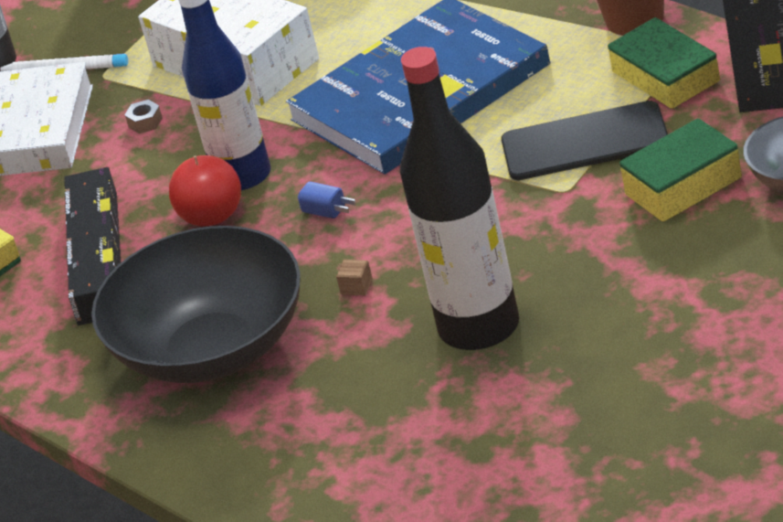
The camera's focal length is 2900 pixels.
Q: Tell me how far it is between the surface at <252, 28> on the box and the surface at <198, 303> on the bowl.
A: 0.37 m
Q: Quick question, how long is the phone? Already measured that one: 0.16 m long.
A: That's given as 0.16 m.
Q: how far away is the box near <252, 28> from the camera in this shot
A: The camera is 3.08 m from the box near <252, 28>.
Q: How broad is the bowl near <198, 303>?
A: 0.2 m wide.
